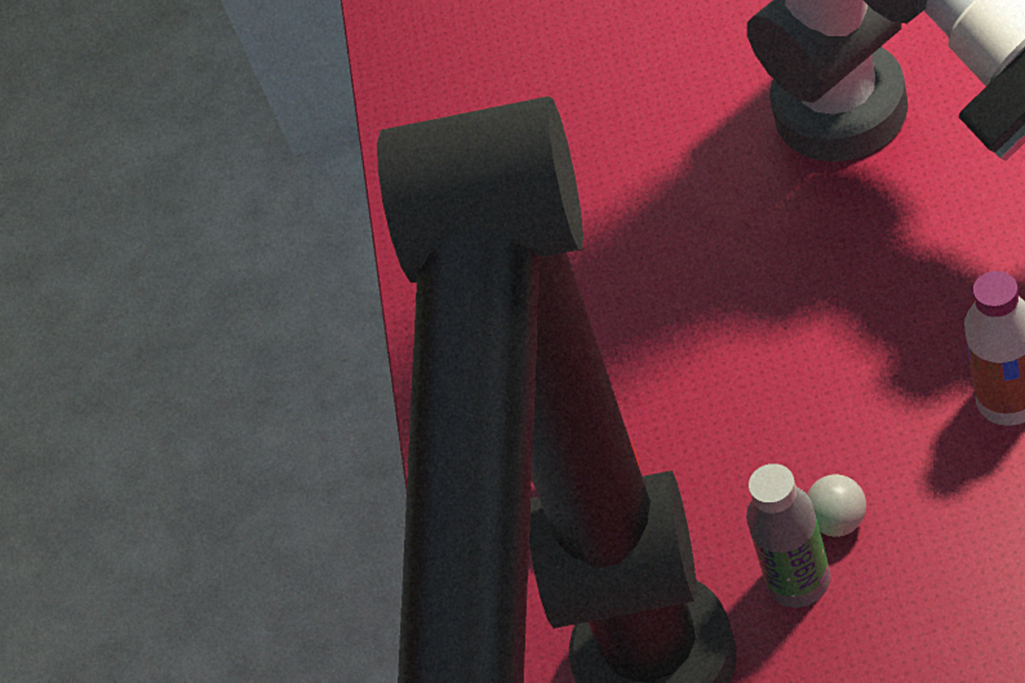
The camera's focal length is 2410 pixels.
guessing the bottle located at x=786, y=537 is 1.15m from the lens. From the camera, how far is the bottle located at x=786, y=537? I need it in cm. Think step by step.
Physical size ≈ 4.4 cm
Edge pixels: (754, 544), (818, 526)
Size in the image = √((818 − 754)² + (544 − 526)²) = 66 px
Distance = focal length × physical size ÷ size in the image = 2410 × 4.4 ÷ 66 = 160.7 cm
